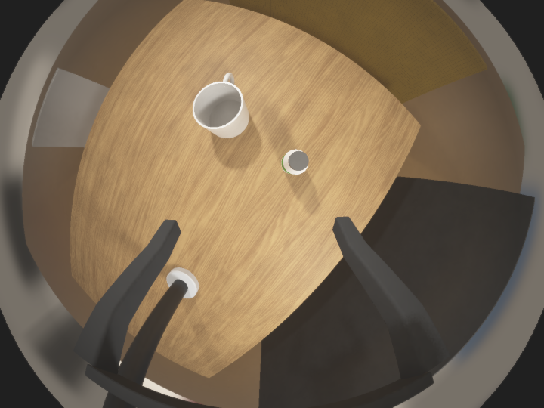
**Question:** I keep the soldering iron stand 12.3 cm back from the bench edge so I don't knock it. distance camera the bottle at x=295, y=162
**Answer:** The scene depth at the bottle at x=295, y=162 is 26.2 cm.

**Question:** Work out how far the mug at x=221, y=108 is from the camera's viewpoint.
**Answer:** The range from the camera to the mug at x=221, y=108 is 33.7 cm.

